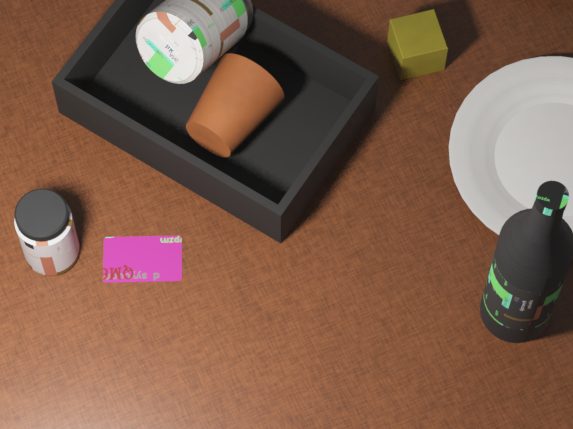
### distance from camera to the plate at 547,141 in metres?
Around 2.07 metres.

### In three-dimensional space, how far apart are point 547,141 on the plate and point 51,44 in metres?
Around 0.58 metres.

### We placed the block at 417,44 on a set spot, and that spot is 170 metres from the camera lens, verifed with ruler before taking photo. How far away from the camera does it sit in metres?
About 2.07 metres, going by the photo. Is 170 metres a typo?

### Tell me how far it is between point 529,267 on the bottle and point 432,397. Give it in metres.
Around 0.22 metres.

